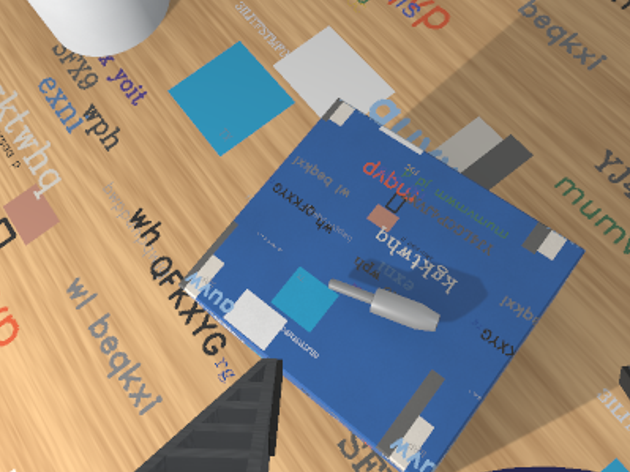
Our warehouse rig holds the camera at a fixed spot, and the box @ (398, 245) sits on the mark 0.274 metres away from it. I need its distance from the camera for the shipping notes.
0.274 metres
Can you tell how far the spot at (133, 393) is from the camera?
0.332 metres
